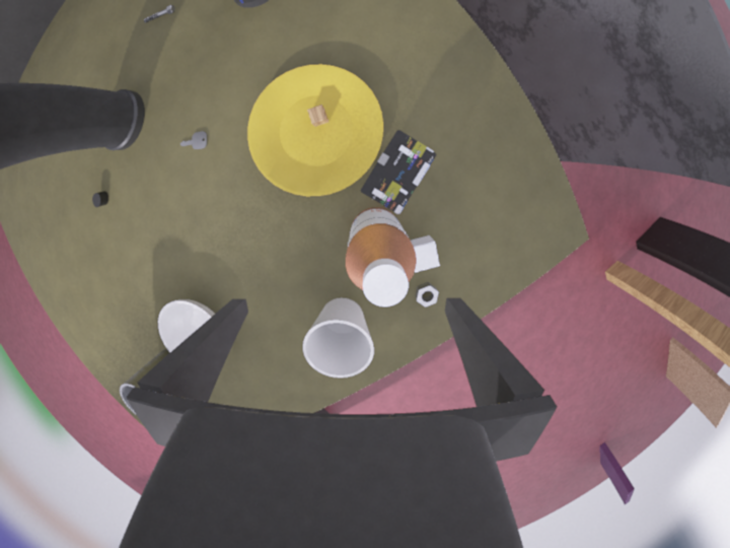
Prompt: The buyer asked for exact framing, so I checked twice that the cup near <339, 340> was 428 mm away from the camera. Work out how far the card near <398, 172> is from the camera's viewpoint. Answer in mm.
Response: roughly 362 mm

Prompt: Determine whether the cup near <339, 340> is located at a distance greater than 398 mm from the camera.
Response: yes

